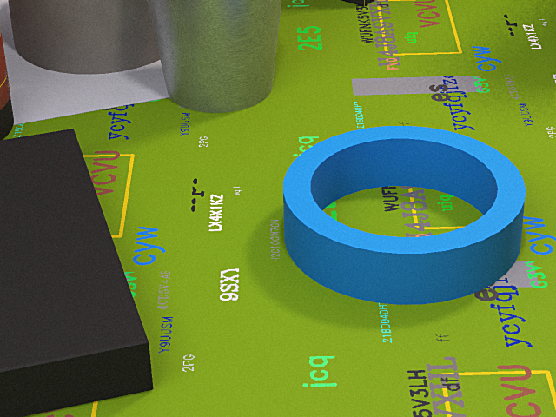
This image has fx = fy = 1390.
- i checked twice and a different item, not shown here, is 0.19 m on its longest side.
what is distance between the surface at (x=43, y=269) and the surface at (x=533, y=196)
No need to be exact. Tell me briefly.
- Roughly 0.22 m.
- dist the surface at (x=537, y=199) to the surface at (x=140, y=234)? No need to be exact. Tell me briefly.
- The distance is about 0.17 m.
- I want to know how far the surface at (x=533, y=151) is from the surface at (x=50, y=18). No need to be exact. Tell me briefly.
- Roughly 0.25 m.
